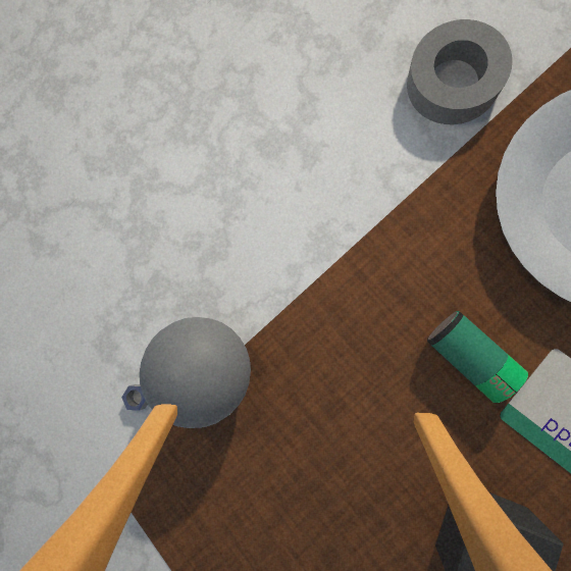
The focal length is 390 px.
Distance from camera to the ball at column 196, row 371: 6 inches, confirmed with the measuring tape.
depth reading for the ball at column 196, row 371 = 6 inches.
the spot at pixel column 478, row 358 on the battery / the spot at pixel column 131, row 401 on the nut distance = 6.5 inches.
